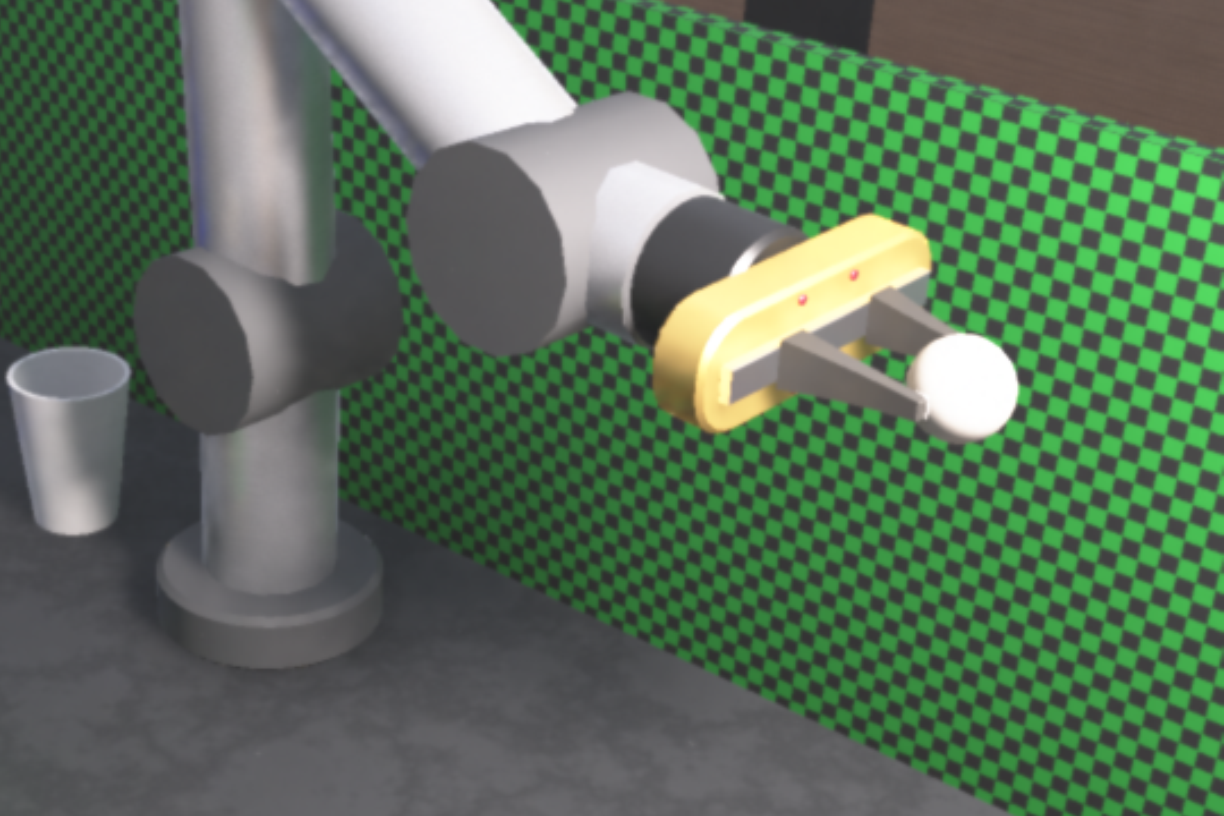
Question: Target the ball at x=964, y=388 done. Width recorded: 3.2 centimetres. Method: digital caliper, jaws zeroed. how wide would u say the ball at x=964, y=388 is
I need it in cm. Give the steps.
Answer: Physical size ≈ 3.2 cm (from the question)
So the width is 3.2 cm.
